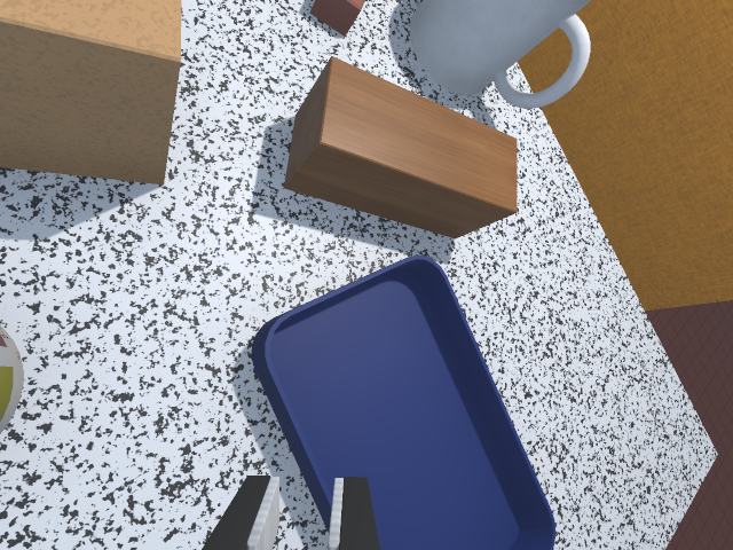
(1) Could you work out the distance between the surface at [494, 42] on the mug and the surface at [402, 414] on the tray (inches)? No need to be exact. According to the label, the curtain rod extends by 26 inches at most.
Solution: 9 inches
